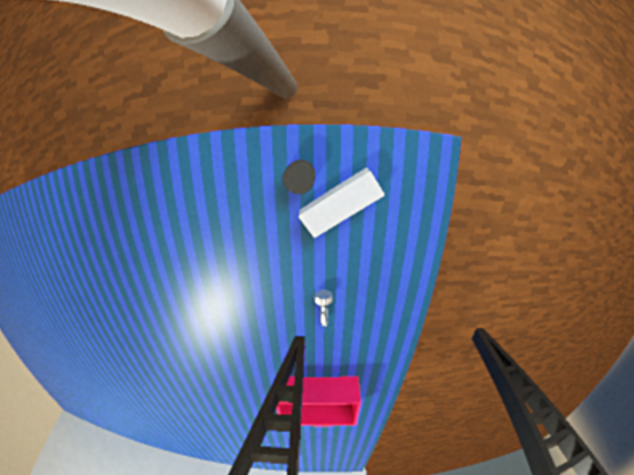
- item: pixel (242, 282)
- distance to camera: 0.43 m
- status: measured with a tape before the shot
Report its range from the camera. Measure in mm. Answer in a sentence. It's 430 mm.
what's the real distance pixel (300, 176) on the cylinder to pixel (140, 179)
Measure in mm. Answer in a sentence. It comes to 258 mm.
